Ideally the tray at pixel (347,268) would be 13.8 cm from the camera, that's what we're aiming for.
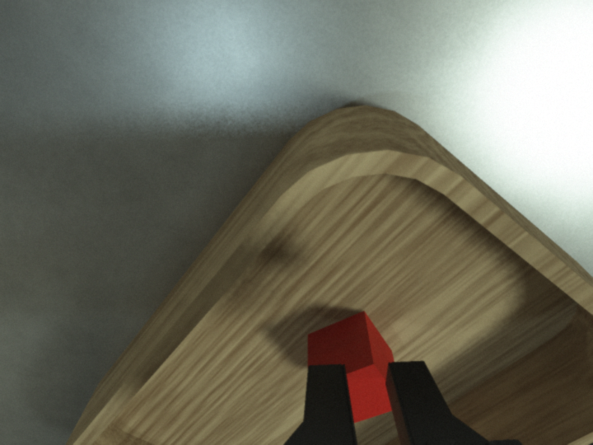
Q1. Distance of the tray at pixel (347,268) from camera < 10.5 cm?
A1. No

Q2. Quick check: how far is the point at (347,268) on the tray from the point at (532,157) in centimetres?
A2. Approximately 7.4 cm

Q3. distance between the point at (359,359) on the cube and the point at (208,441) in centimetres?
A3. Approximately 11.9 cm

